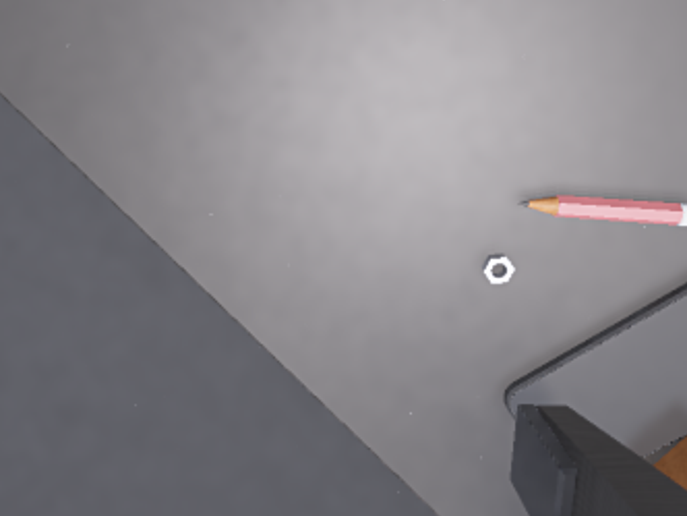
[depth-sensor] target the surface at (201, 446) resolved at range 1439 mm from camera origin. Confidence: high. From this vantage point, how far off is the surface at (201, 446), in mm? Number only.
1439
